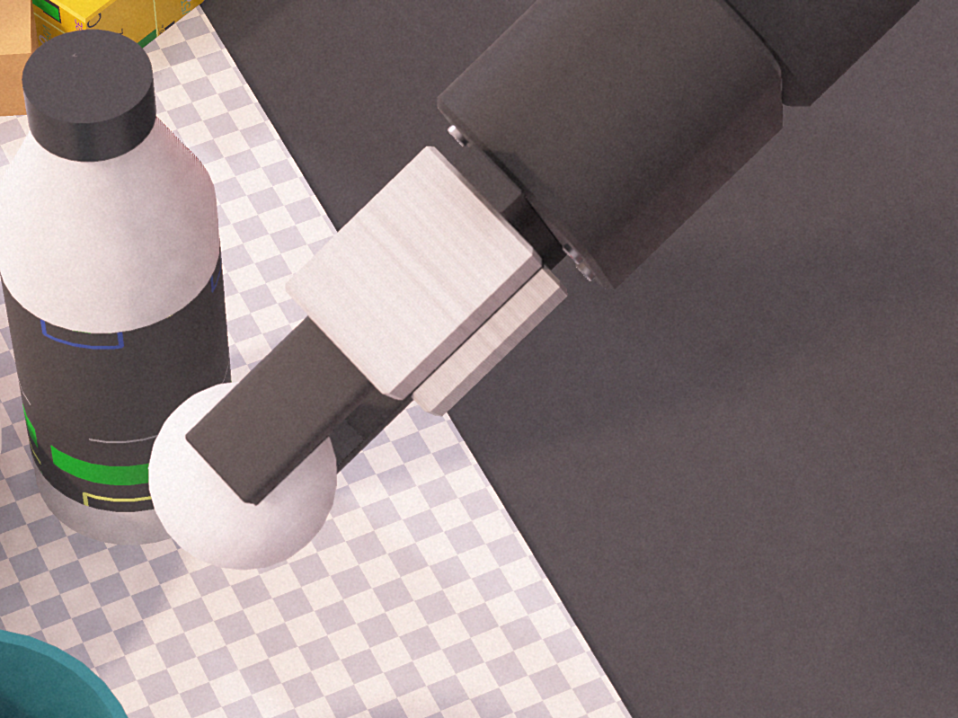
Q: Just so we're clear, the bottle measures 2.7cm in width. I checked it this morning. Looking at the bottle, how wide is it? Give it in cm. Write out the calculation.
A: True size: about 2.7 cm (as stated)
No estimate is needed, so the answer is 2.7 cm.
